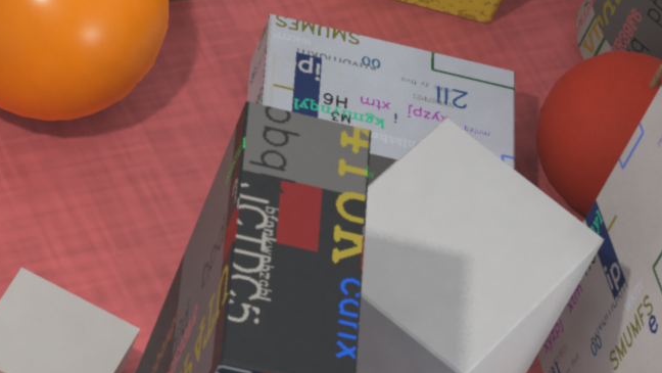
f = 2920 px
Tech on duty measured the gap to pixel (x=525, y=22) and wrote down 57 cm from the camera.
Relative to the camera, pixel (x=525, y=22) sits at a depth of 57 cm.
